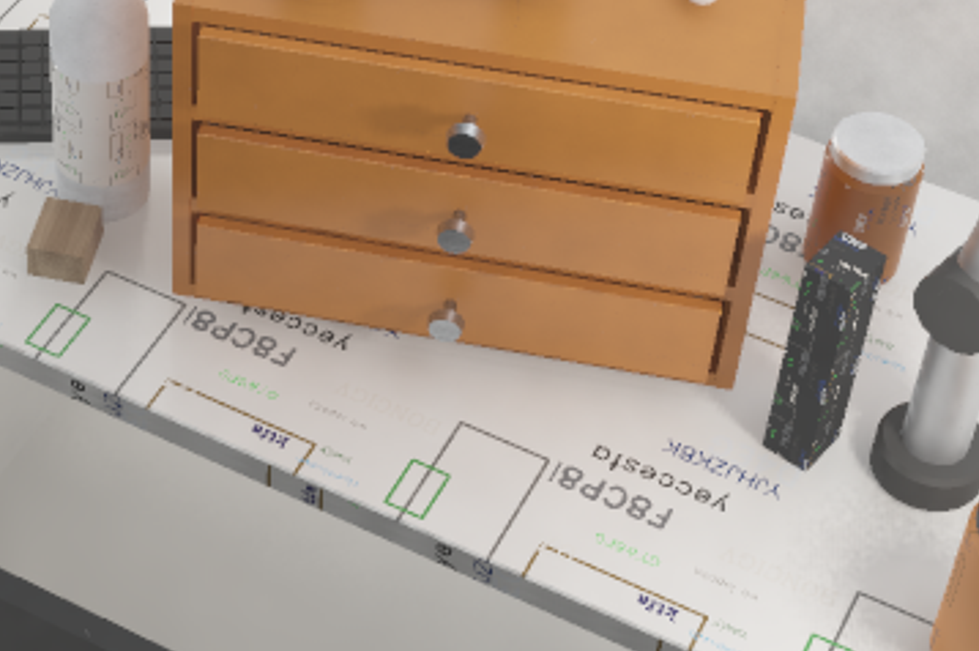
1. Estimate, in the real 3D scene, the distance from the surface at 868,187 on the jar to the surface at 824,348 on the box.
about 0.6 ft
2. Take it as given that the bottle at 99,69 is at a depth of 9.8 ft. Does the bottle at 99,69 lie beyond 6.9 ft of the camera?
yes
